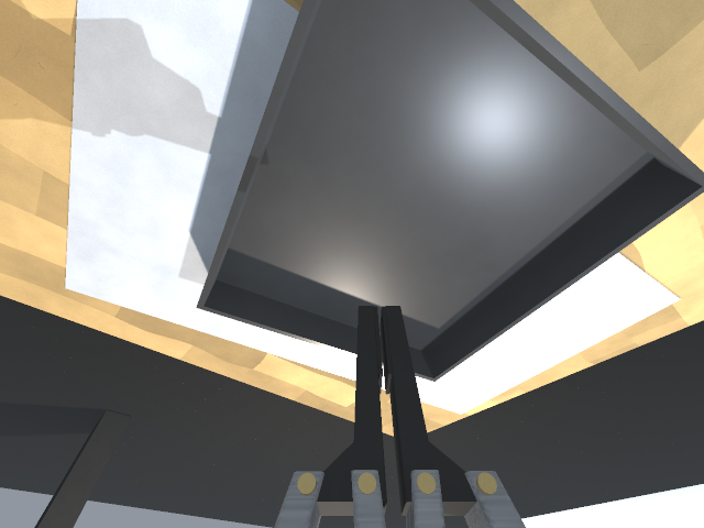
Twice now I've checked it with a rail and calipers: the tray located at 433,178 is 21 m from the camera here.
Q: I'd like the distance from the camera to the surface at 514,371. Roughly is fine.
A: About 38 centimeters
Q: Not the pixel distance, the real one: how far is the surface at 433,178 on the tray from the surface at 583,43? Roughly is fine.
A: About 10 centimeters
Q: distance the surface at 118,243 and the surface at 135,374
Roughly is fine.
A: About 169 centimeters
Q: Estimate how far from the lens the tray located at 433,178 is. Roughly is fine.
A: I think there's been a mix-up: it looks like 21 centimeters, not 21 m.
